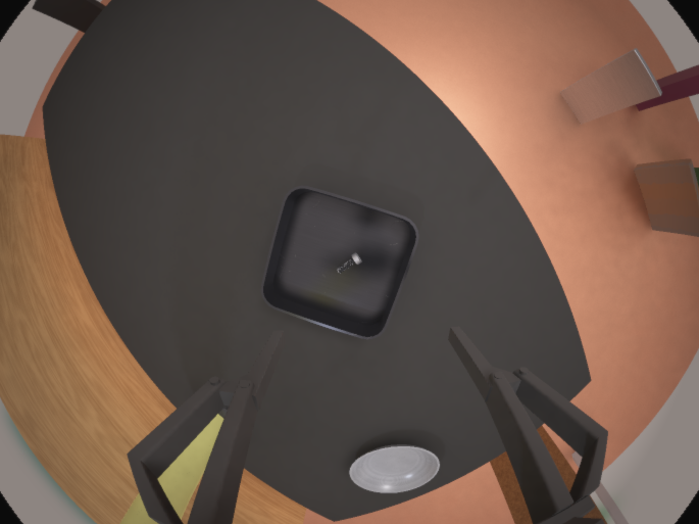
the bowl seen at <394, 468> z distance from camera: 0.308 metres
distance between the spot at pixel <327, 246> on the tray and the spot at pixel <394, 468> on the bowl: 0.352 metres
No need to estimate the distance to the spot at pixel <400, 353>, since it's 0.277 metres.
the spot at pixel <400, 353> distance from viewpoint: 0.277 metres
